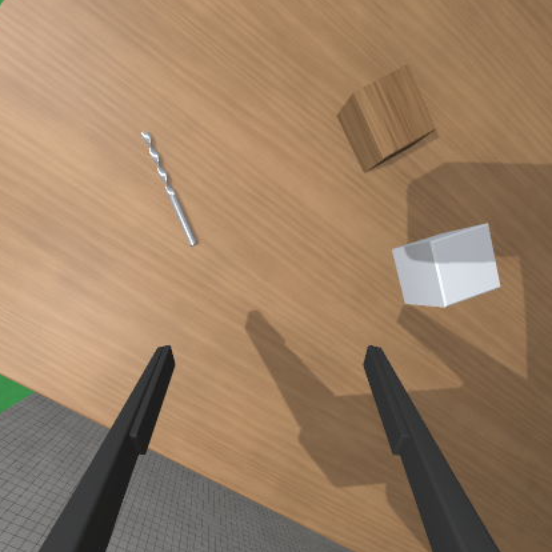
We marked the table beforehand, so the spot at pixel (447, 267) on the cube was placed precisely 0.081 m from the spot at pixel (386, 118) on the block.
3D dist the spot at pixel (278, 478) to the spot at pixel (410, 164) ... 0.202 m.
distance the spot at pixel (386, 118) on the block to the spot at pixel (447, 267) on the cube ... 0.081 m.
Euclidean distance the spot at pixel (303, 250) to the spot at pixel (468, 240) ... 0.083 m.
